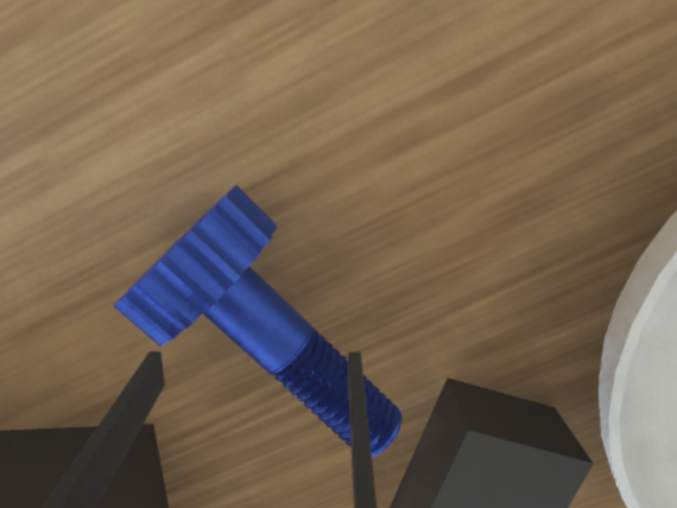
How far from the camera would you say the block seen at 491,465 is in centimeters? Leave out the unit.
16.5
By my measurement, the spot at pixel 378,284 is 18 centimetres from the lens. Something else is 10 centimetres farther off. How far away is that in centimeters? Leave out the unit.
28
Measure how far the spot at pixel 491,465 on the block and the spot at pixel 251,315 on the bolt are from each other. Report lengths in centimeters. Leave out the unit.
9.4
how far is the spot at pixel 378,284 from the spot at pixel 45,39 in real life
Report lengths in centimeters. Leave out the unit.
13
